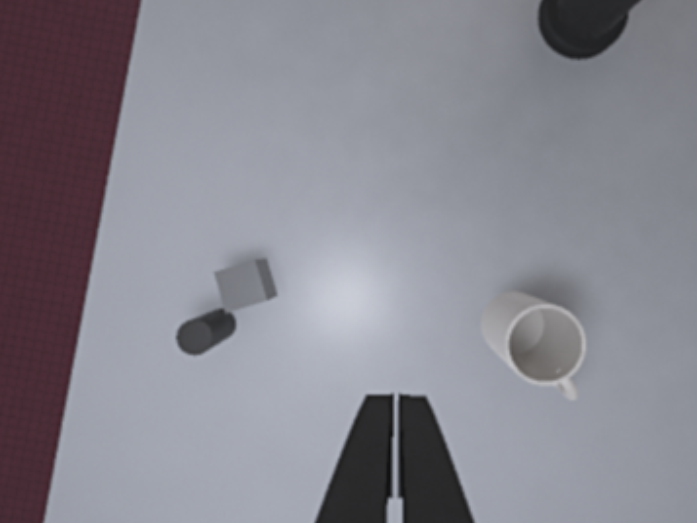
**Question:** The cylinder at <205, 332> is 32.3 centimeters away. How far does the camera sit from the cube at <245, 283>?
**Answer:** About 33.6 centimeters.

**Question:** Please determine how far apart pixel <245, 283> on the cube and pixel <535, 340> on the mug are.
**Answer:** About 23.6 centimeters.

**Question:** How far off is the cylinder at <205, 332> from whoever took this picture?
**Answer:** 32.3 centimeters.

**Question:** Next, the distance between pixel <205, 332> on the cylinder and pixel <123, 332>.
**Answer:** About 10 centimeters.

